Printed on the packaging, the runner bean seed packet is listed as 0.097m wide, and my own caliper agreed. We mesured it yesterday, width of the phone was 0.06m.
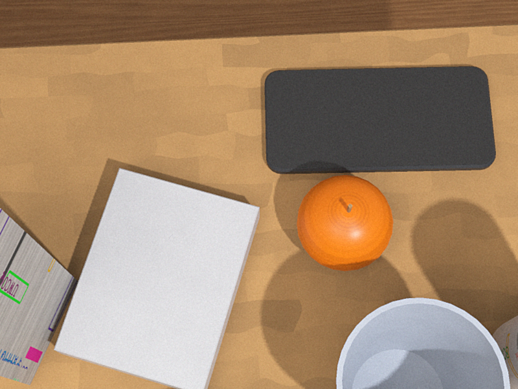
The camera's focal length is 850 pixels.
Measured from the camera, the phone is 0.46m away.
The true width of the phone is 0.06m.
